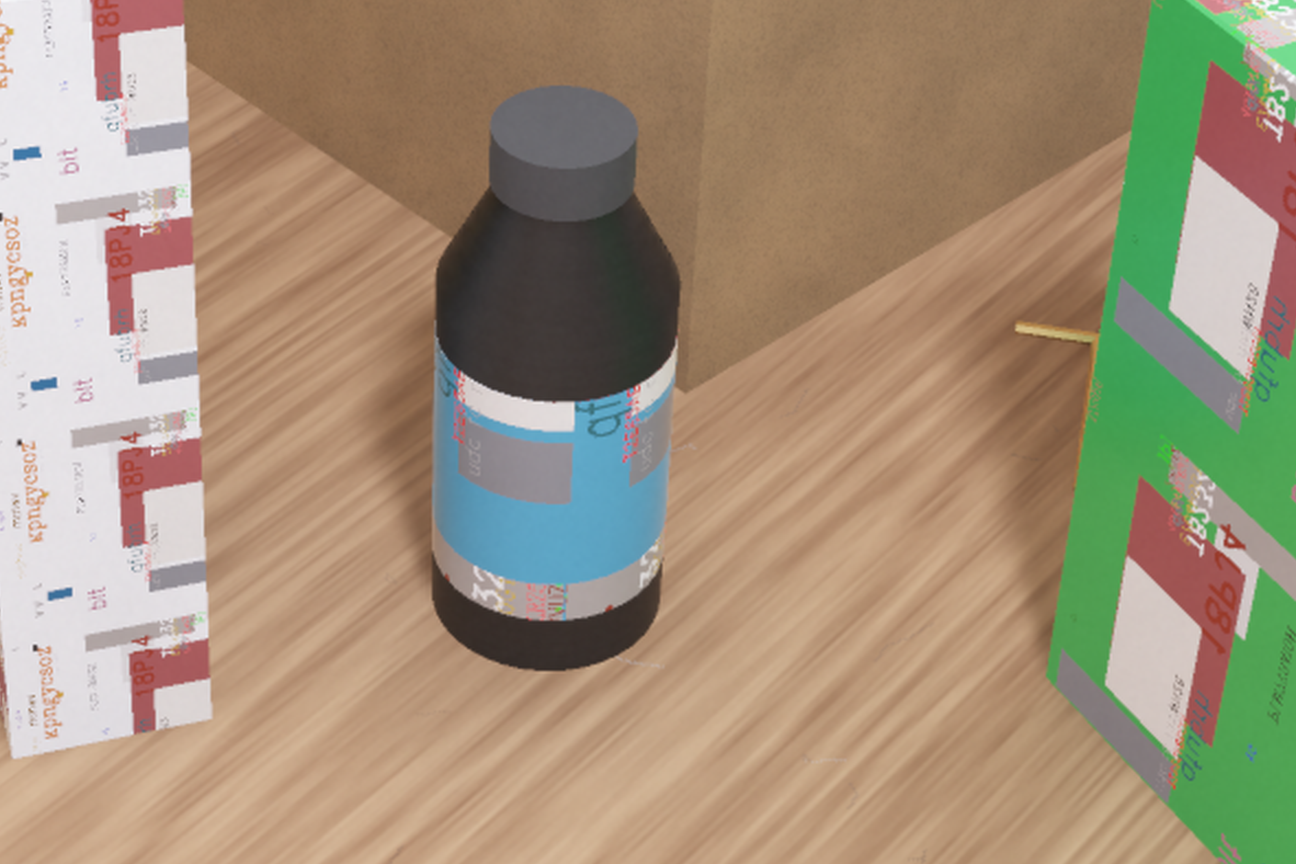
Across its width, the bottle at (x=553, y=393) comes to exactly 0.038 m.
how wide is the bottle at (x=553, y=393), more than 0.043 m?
Nope.

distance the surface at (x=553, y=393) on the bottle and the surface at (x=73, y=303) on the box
0.079 m.

